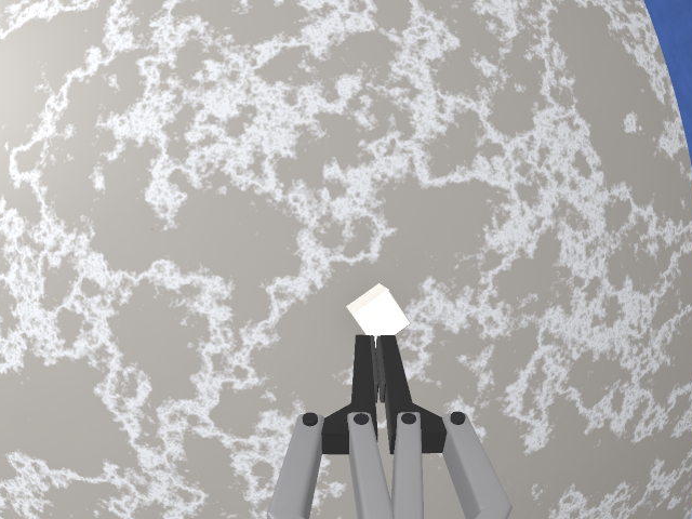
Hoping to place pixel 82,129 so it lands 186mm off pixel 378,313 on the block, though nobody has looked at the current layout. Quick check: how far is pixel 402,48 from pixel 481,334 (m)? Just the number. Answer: 0.193
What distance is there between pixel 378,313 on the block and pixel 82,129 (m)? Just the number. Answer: 0.211
